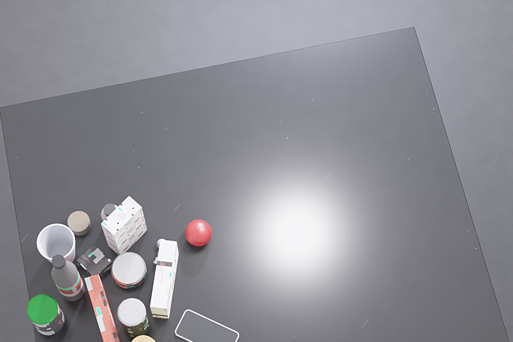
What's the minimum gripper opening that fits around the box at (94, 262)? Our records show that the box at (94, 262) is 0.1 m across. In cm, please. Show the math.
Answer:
Actual size = 10.0 cm, as given
Answer: 10.0 cm
